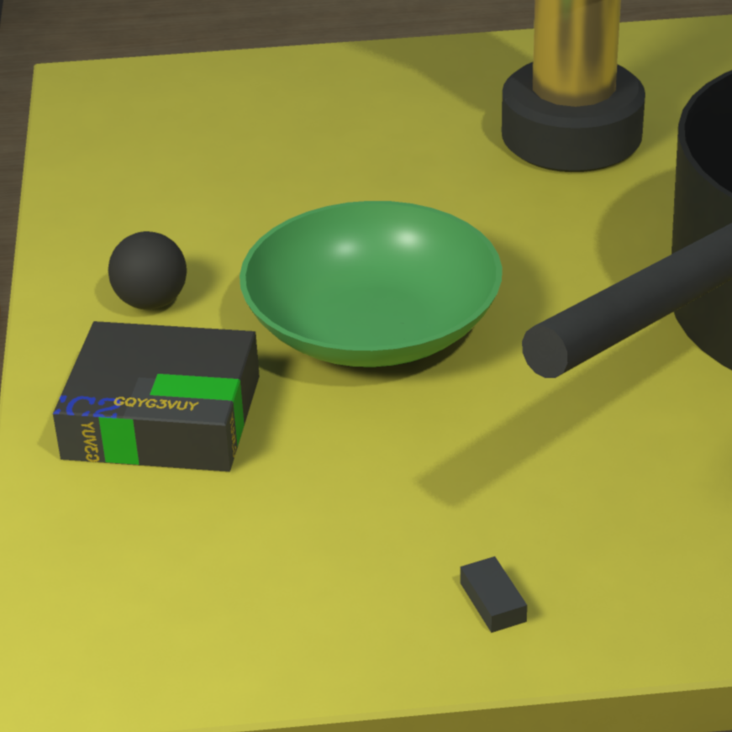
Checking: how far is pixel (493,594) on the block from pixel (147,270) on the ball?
A straight line from pixel (493,594) on the block to pixel (147,270) on the ball would be 26.6 centimeters long.

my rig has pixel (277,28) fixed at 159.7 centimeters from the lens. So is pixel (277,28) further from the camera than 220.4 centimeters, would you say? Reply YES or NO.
NO.

